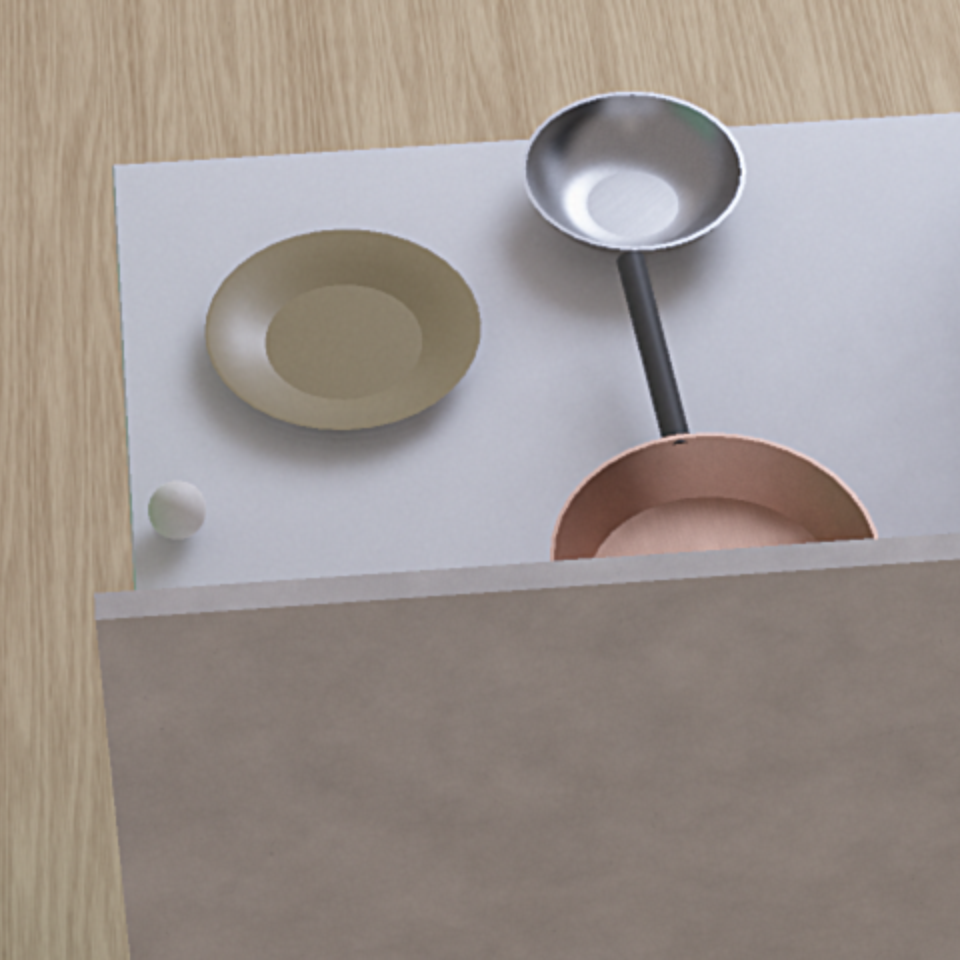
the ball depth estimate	3.23 meters.
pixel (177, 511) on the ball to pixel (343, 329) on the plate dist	0.25 meters.
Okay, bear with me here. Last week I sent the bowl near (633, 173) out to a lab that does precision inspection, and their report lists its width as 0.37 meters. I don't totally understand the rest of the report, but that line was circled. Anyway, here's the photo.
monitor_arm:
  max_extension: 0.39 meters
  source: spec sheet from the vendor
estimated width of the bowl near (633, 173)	0.37 meters.
